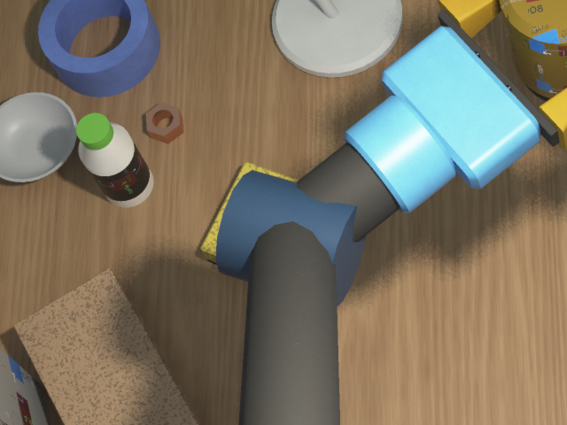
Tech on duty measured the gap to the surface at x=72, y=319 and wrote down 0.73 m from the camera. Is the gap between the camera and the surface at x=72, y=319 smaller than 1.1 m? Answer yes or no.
Yes.
